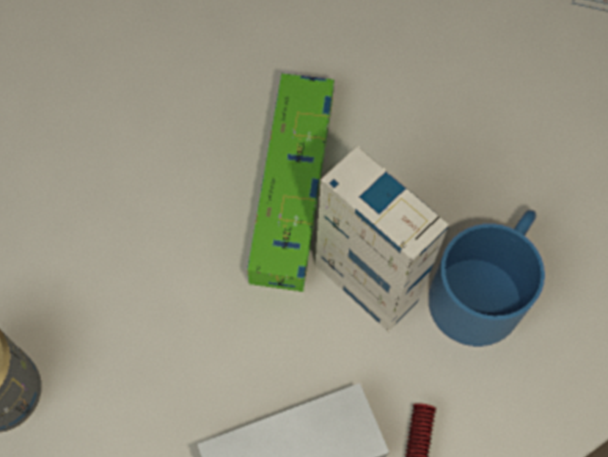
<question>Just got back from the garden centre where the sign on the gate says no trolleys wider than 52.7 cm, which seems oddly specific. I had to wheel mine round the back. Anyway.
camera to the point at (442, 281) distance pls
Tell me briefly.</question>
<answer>Seen from the camera, the point at (442, 281) lies at a depth of 78.2 cm.</answer>
